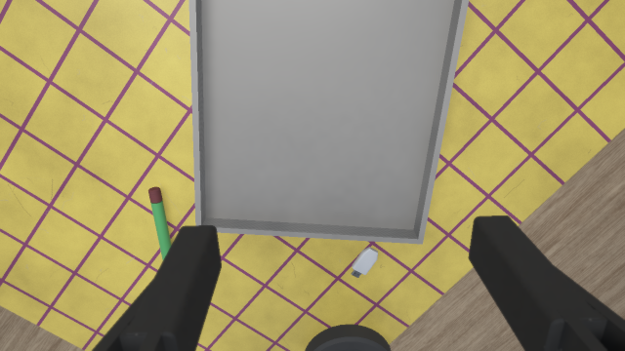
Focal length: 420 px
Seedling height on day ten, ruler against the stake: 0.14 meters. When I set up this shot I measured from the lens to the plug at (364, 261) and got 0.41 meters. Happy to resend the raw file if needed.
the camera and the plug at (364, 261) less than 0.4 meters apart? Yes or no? No.
